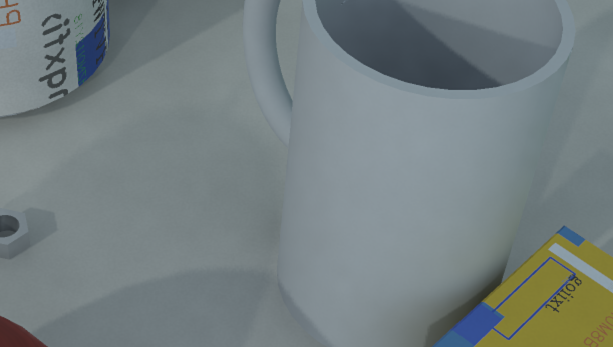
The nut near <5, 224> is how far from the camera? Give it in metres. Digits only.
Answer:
0.347
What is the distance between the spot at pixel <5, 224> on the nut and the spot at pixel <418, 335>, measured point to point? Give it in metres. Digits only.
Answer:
0.126
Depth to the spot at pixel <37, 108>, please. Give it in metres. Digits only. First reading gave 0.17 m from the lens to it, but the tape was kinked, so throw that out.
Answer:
0.387
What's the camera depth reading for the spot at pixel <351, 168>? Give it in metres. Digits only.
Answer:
0.279
